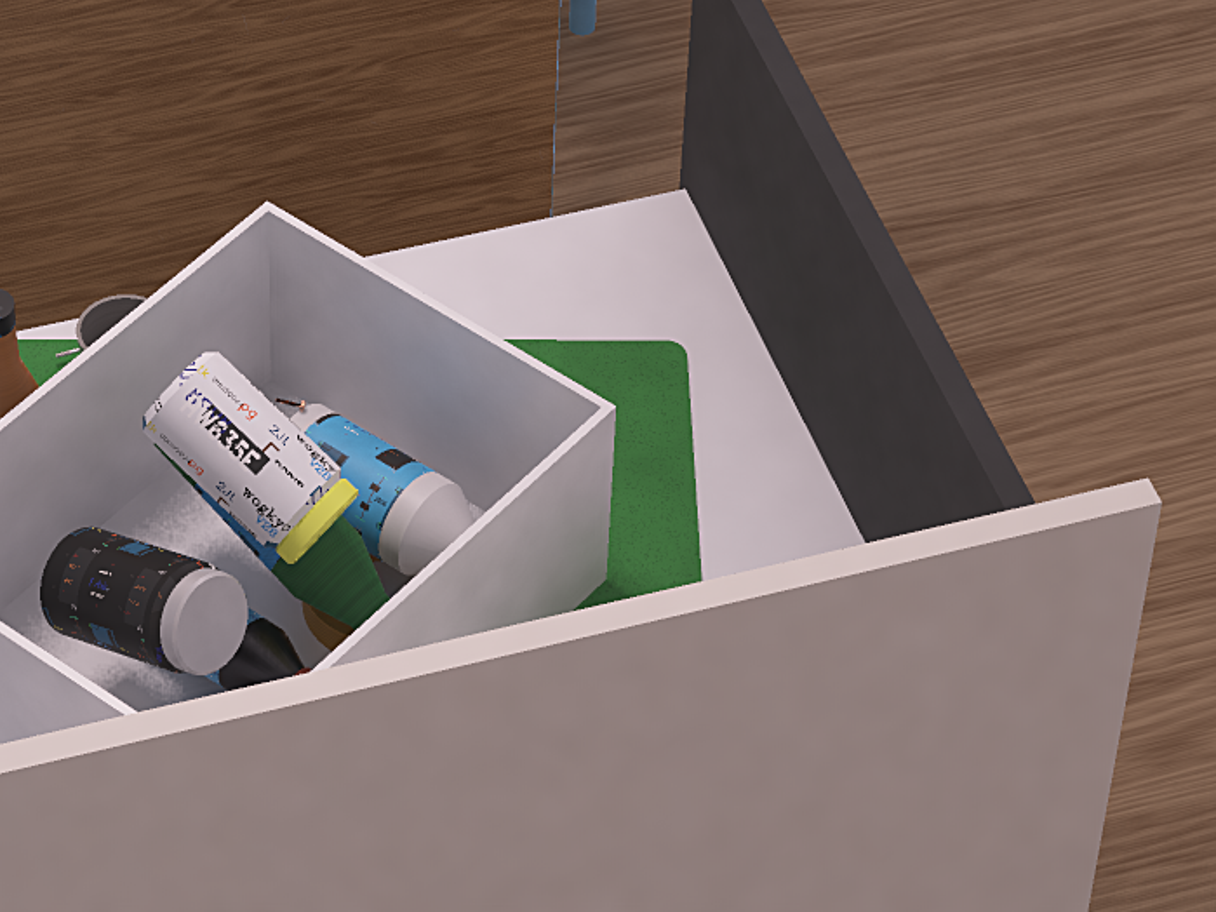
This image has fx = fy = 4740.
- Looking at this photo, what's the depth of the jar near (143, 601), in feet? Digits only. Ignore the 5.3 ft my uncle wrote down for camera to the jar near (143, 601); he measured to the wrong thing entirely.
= 9.8
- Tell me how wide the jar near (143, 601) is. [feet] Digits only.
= 0.2
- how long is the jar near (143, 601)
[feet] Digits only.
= 0.5
